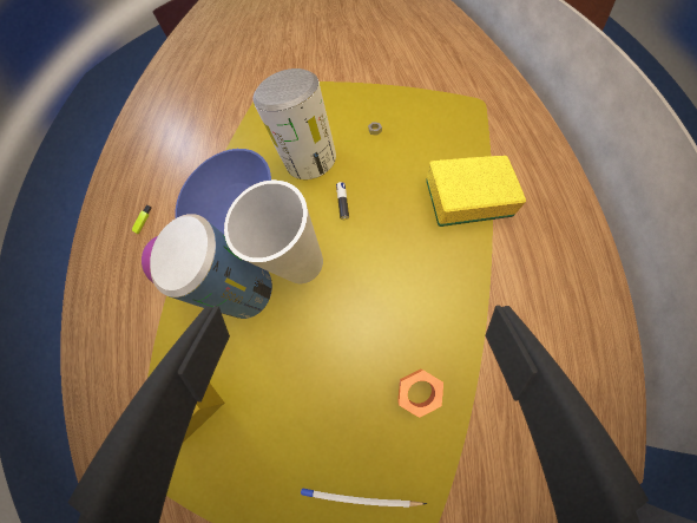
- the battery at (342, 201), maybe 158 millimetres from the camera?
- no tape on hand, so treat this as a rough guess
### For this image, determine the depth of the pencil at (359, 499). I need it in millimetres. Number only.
211

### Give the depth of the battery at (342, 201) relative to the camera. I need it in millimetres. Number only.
305

